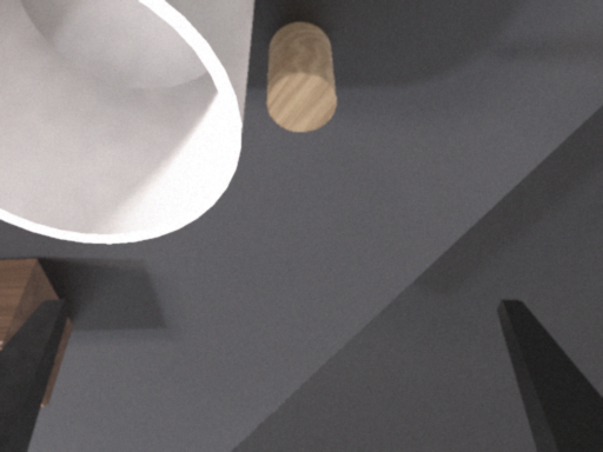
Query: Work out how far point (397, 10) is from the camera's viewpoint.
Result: Looks like 19.8 centimetres.
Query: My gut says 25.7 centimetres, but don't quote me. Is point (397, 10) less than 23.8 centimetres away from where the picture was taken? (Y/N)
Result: Y
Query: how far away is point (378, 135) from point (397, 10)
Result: Somewhere around 5.3 centimetres.
